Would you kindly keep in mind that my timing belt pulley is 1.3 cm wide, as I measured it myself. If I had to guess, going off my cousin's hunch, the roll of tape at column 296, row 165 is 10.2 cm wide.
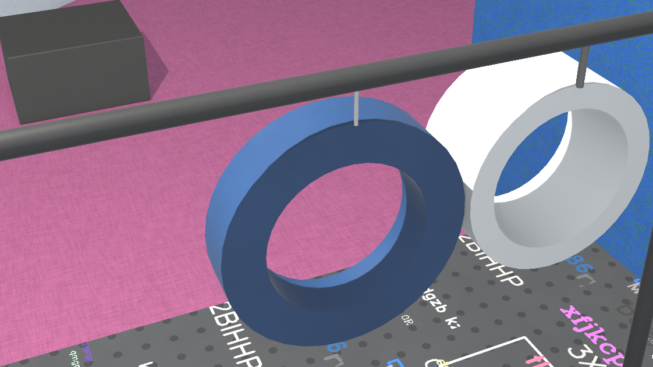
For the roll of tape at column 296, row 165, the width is 11.2 cm.
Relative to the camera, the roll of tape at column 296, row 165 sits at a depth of 34.5 cm.
